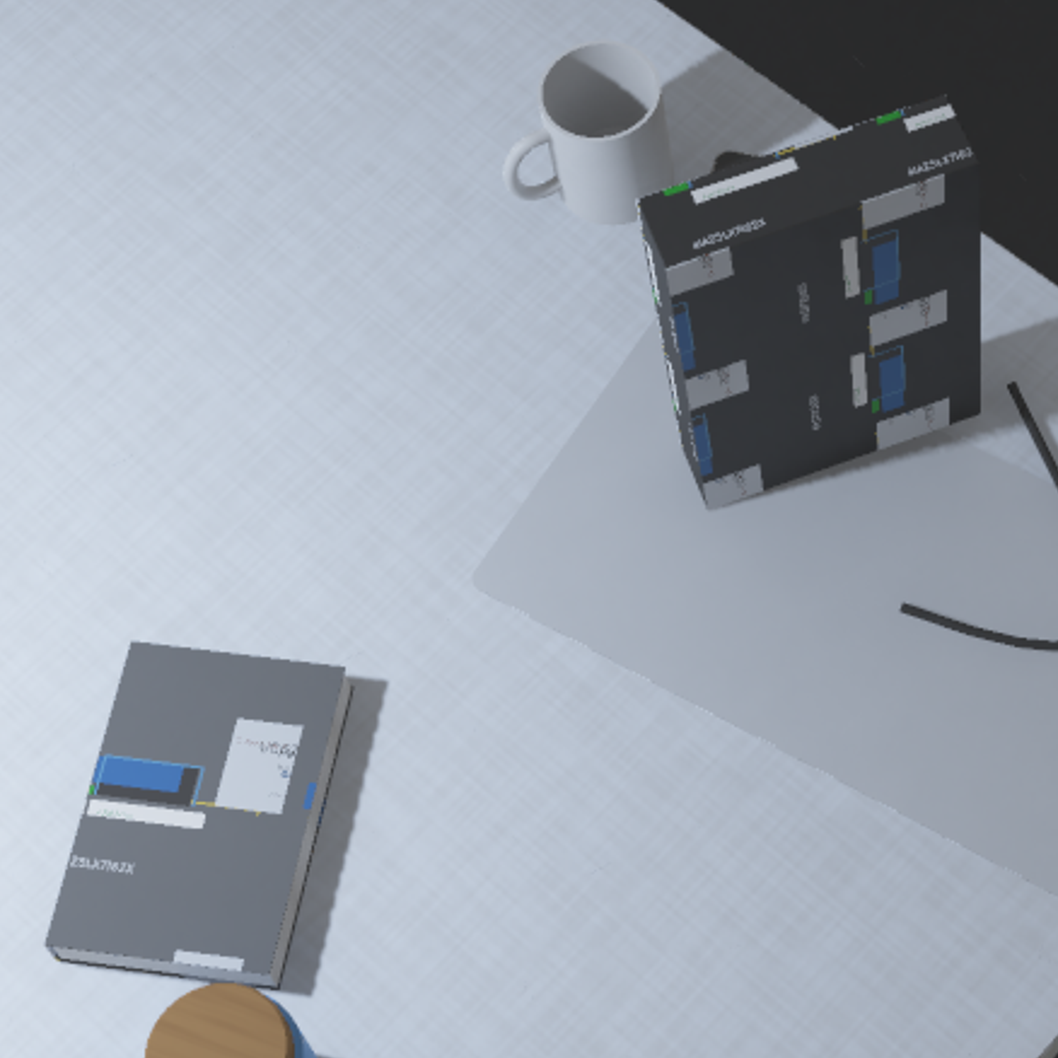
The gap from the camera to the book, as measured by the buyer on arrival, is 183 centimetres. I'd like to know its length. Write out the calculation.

Depth ≈ 183.0 cm (from the question)
Edge pixels: (159, 975), (238, 656)
Span in pixels = sqrt((238 - 159)^2 + (975 - 656)^2) = 329 px
Focal length ≈ 3030 px
Real span = depth * span in pixels / focal length = 183.0 * 329 / 3030 = 19.9 cm
